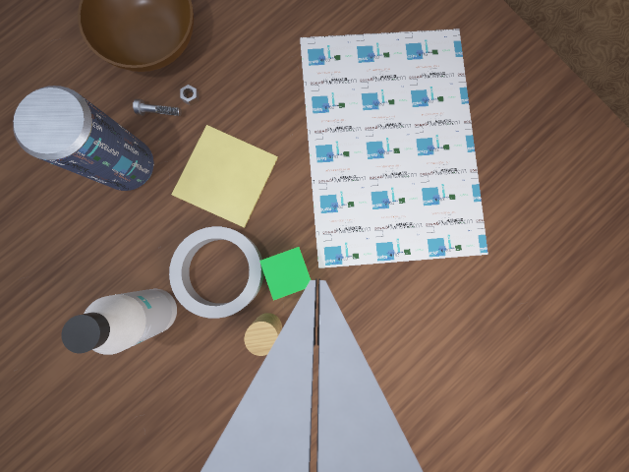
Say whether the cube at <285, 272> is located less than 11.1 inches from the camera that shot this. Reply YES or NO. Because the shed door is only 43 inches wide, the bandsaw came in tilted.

NO.

